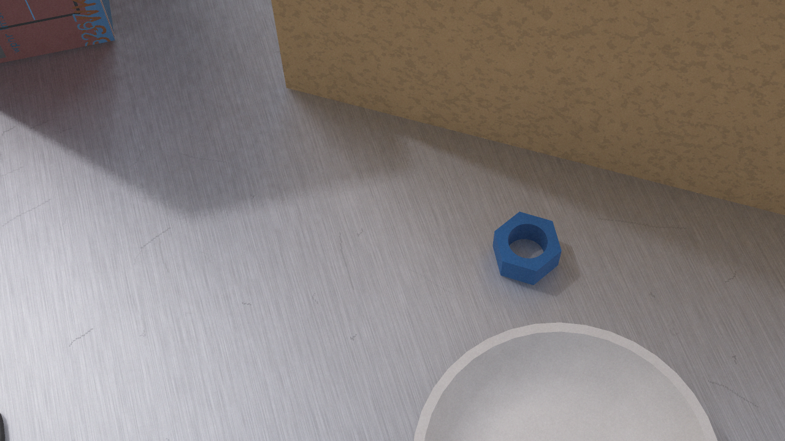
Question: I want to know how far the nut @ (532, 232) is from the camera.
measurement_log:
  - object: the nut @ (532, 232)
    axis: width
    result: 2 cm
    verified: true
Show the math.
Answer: Real size ~ 2.0 cm, as given
Edge pixels: (494, 239), (559, 257)
Size in pixels = sqrt((559 - 494)**2 + (257 - 239)**2) = 67 px
Focal length ~ 1090 px
Depth = focal length * real size / size in pixels = 1090 * 2.0 / 67 = 32.5 cm
